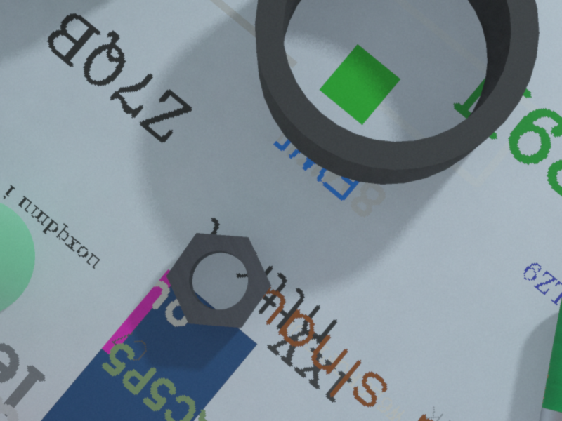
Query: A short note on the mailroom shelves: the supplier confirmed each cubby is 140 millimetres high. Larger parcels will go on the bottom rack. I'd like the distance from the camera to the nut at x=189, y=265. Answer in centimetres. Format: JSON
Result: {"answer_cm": 43.7}
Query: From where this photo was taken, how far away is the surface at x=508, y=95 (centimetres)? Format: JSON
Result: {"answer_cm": 41}
